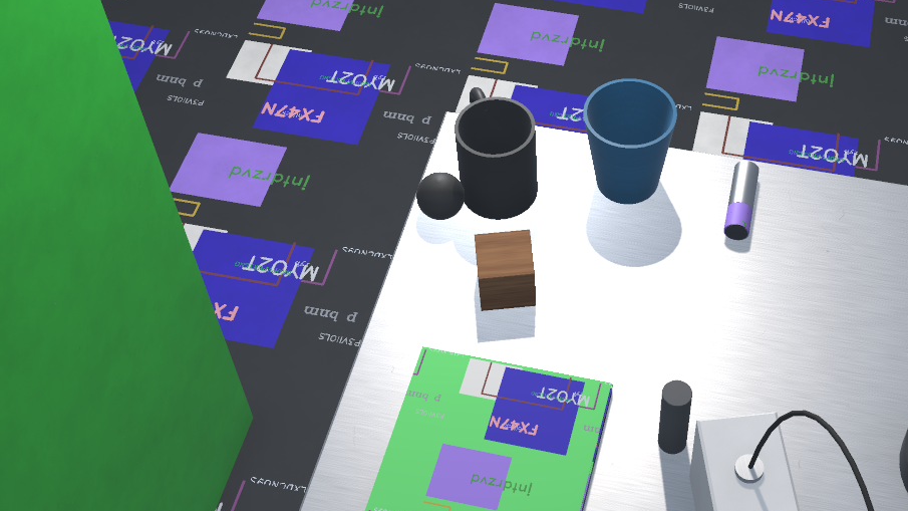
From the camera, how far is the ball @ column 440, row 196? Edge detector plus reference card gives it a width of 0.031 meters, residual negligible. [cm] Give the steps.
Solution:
True span ≈ 3.1 cm (your figure)
Edge pixels: (416, 195), (464, 195)
Apparent span = 464 - 416 = 48 px
Focal length ≈ 1400 px
Distance from the camera = focal length * true span / apparent span = 1400 * 3.1 / 48 = 90.4 cm
